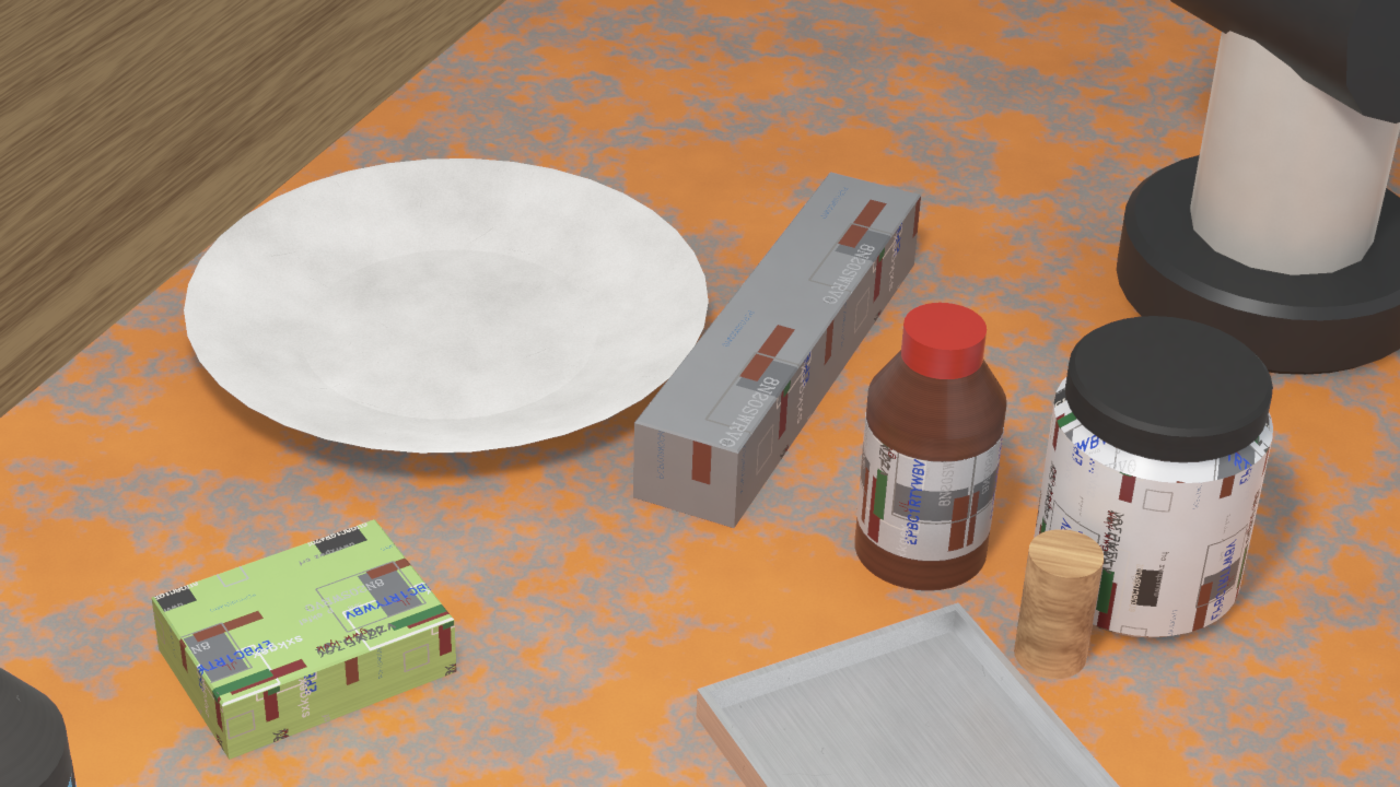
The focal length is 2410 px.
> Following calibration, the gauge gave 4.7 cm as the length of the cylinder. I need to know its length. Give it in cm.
4.7
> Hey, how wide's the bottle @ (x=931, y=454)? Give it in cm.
4.2
